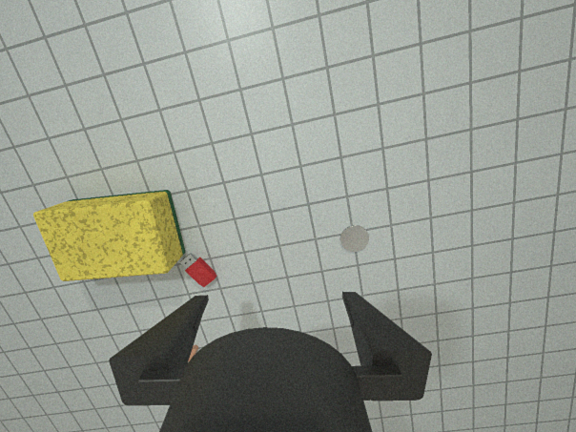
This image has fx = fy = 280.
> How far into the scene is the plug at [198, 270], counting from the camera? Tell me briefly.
Looks like 0.262 m.
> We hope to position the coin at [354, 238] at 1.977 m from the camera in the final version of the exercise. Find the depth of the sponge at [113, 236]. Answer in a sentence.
It's 0.219 m away.
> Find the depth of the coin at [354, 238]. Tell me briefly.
About 0.253 m from the camera.
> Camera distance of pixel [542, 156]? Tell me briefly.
Close to 0.227 m.
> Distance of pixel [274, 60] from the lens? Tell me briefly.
About 0.211 m from the camera.
